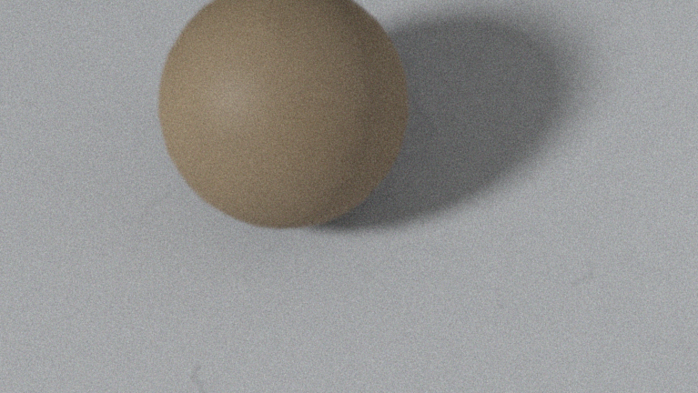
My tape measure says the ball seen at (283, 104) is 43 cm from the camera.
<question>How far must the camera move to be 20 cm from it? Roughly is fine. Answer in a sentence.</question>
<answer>That would be 23 cm.</answer>
